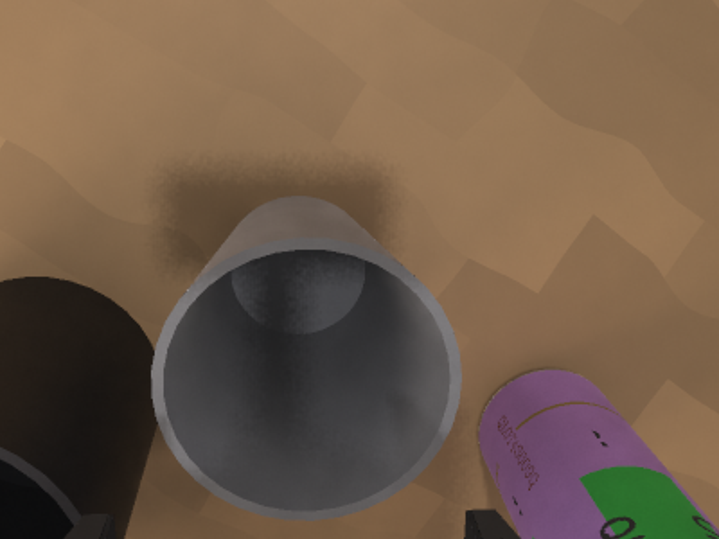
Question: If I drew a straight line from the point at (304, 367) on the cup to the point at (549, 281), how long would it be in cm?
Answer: Around 10 centimeters.

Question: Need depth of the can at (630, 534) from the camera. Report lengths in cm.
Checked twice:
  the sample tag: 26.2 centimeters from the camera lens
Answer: It's roughly 22.3 centimeters from the lens.

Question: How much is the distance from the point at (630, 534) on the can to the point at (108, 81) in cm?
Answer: It comes to 21.5 centimeters.

